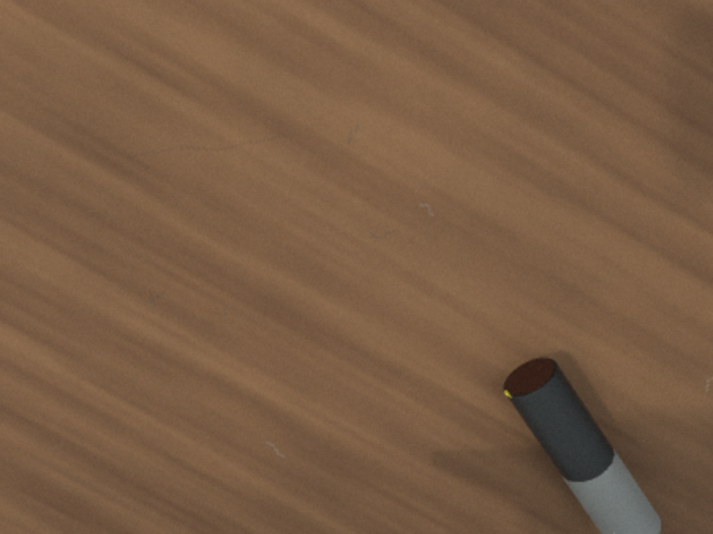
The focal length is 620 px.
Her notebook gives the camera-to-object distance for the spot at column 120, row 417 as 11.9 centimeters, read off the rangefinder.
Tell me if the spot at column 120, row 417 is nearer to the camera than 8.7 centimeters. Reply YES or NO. NO
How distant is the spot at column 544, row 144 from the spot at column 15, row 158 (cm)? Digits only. 9.3
